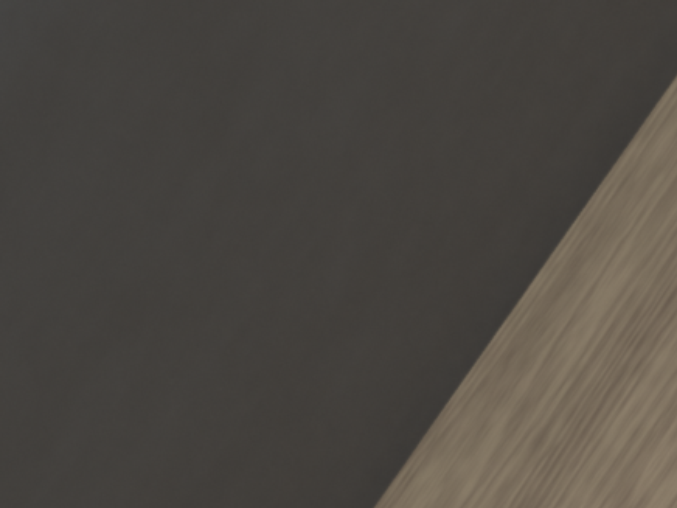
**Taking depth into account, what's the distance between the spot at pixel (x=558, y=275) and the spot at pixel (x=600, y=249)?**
0.029 meters

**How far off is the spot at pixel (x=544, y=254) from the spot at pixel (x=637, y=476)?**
0.135 meters

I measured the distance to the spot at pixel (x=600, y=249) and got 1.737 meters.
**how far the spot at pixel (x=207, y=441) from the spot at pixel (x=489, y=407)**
0.384 meters

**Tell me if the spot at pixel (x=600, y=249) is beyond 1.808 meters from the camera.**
nope

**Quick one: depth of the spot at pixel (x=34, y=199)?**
1.024 meters

